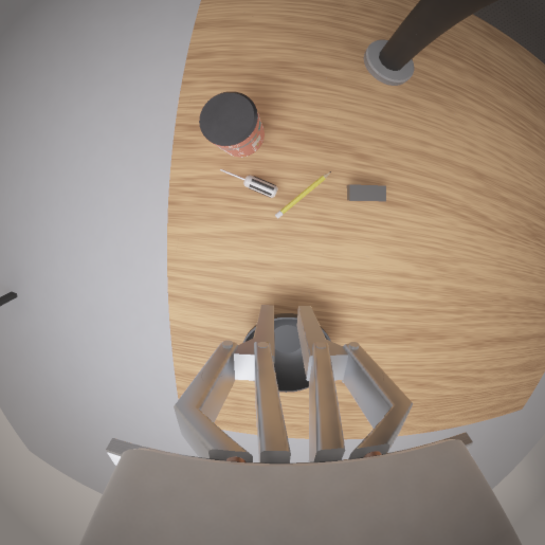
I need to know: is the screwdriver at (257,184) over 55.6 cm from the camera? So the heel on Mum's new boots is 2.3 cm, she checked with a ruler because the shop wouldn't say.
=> no
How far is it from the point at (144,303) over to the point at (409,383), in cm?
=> That's roughly 132.3 cm.
